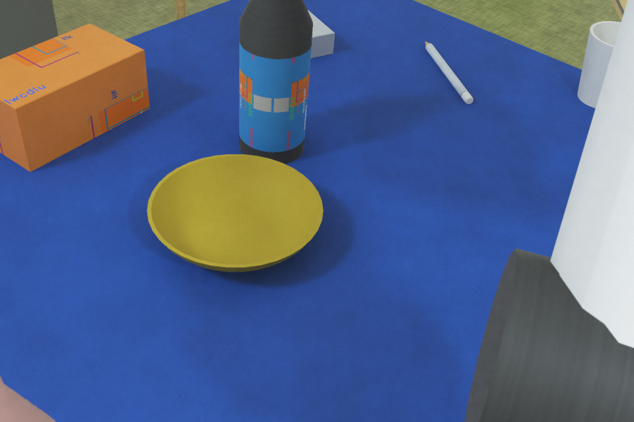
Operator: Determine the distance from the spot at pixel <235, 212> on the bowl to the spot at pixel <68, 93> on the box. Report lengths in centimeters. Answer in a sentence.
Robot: The spot at pixel <235, 212> on the bowl and the spot at pixel <68, 93> on the box are 17.9 centimetres apart.
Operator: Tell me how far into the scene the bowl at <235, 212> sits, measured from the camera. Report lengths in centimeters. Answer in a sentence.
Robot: The distance from the camera to the bowl at <235, 212> is 59.2 centimetres.
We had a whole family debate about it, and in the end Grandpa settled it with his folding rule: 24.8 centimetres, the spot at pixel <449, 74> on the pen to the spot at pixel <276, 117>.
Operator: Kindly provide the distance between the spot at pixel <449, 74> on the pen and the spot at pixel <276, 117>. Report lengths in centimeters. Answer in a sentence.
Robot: Measured in 3D, the distance from the spot at pixel <449, 74> on the pen to the spot at pixel <276, 117> is 24.8 centimetres.
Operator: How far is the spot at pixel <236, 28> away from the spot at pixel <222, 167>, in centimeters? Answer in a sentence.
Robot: The Euclidean distance from the spot at pixel <236, 28> to the spot at pixel <222, 167> measures 29.2 centimetres.
